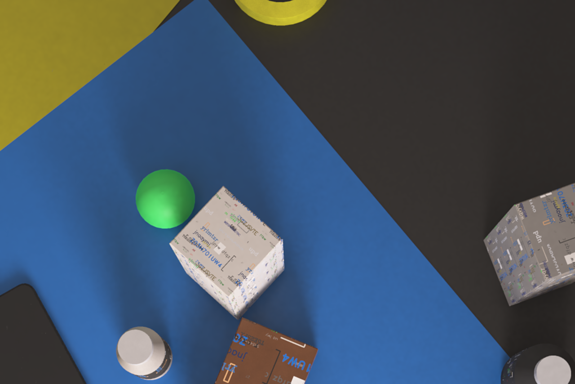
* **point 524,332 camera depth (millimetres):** 1336
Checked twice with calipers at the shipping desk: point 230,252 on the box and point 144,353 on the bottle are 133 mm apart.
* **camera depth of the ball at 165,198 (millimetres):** 1379
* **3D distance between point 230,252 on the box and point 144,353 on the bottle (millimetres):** 133
